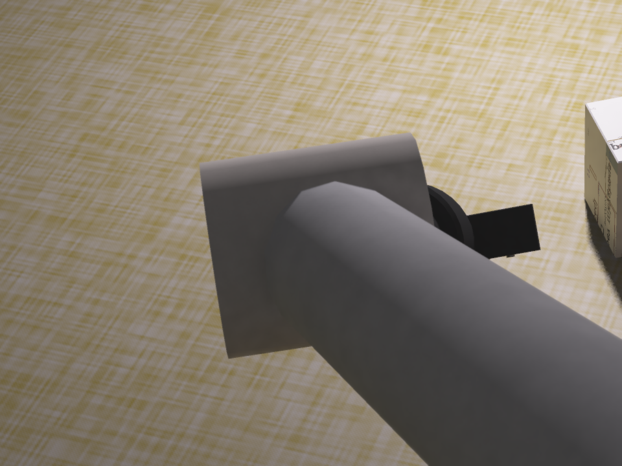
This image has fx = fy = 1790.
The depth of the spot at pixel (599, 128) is 1.094 metres.
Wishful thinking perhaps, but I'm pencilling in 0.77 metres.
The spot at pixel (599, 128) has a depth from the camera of 1.094 metres.
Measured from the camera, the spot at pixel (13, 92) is 1.318 metres away.
